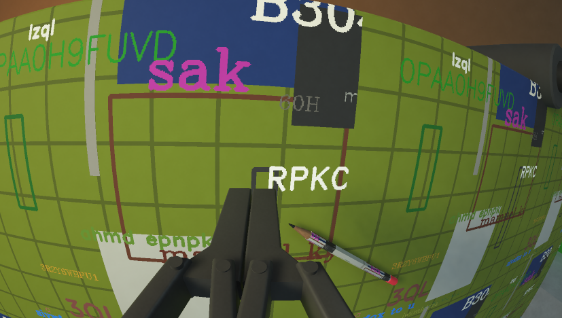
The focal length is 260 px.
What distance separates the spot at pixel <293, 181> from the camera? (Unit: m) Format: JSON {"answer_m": 0.171}
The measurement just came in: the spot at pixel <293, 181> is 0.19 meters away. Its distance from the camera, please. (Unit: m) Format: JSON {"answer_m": 0.19}
